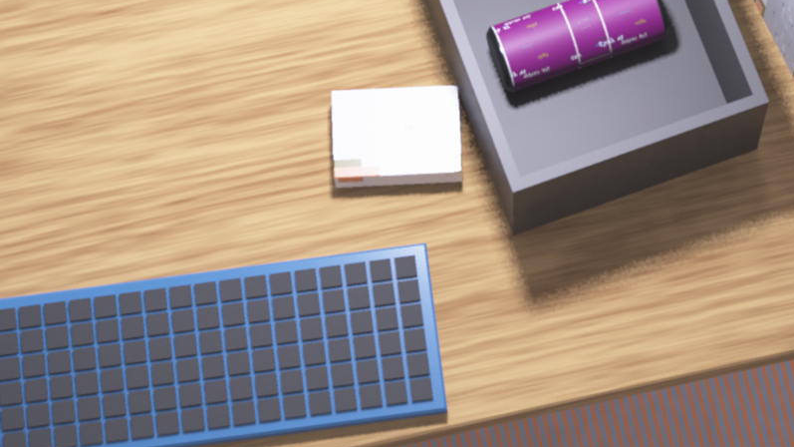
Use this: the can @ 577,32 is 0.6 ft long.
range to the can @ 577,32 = 9.9 ft
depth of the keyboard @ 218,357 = 9.8 ft
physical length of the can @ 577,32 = 0.6 ft
